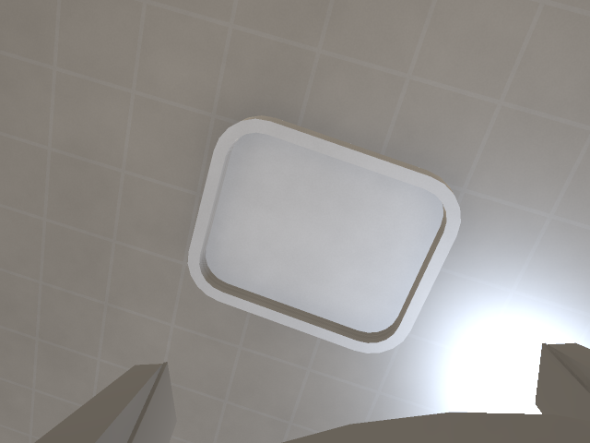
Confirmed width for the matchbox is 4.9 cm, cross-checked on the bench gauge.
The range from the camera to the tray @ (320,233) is 26 cm.
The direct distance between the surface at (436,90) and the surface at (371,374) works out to 17 cm.
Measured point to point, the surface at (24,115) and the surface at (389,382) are 27 cm apart.
